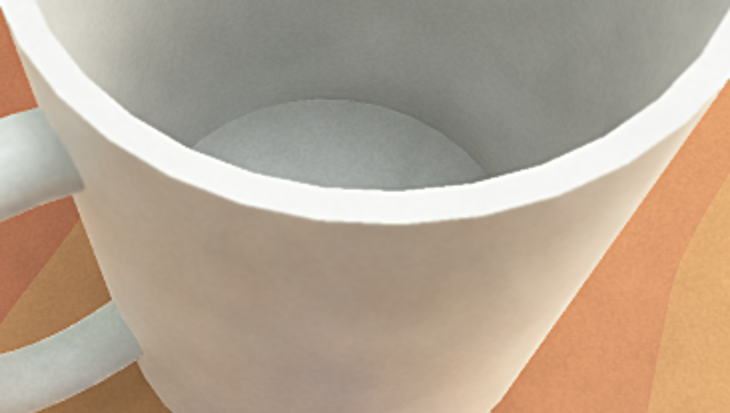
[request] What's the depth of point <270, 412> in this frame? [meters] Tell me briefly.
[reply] Point <270, 412> is at a depth of 0.14m.
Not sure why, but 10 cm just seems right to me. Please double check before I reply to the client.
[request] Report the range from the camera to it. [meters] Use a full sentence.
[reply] Relative to the camera, point <270, 412> sits at a depth of 0.14m.
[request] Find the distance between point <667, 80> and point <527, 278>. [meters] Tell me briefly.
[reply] Point <667, 80> and point <527, 278> are 0.03m apart.
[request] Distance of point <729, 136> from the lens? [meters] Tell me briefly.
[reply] The distance between the lens and point <729, 136> is 0.21m.
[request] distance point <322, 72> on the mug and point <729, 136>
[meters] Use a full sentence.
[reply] The Euclidean distance from point <322, 72> on the mug to point <729, 136> measures 0.079m.
